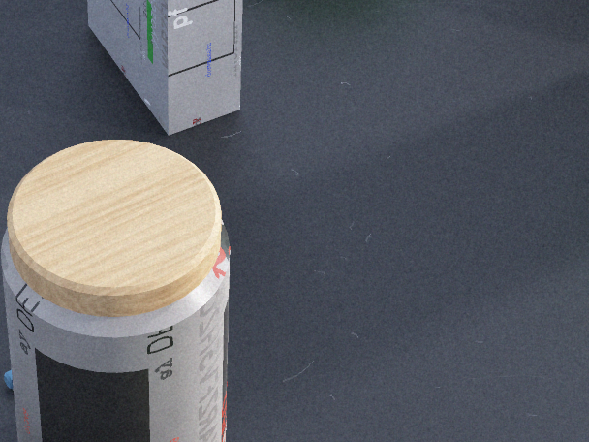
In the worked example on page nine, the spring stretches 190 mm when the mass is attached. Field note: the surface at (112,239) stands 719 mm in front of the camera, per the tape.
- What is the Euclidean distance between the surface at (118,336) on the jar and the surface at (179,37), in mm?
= 238
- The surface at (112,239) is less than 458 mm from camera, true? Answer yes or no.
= No
